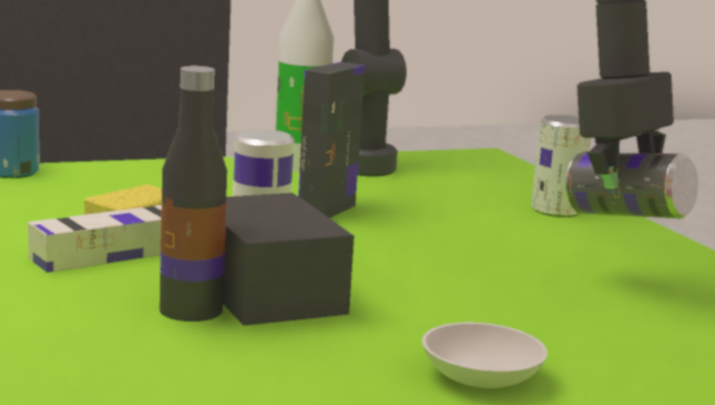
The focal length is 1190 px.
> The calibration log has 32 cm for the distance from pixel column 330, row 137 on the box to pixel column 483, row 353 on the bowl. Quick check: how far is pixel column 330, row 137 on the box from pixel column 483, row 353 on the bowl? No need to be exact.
32 cm.
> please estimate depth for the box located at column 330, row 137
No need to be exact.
102 cm.
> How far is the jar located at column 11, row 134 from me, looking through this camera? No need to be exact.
109 cm.
